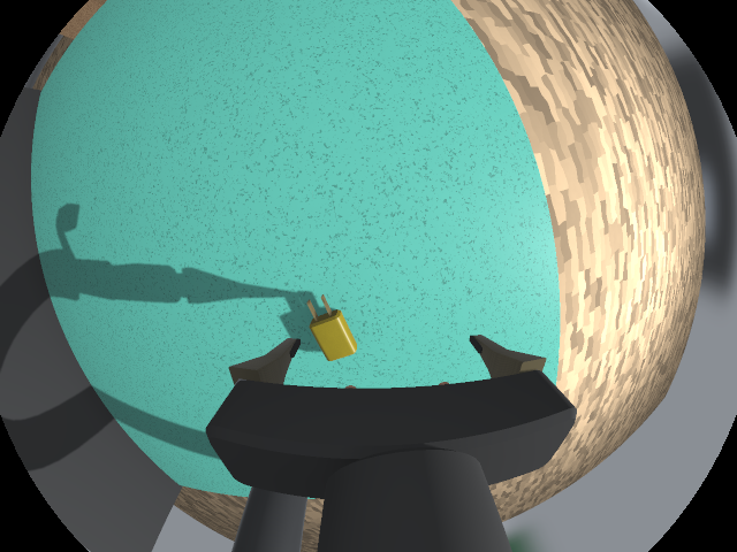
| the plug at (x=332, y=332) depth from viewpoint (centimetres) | 19.2 |
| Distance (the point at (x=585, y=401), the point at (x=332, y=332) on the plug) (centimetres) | 221.3 |
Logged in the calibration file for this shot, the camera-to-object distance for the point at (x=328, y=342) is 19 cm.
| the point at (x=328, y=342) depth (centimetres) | 19 |
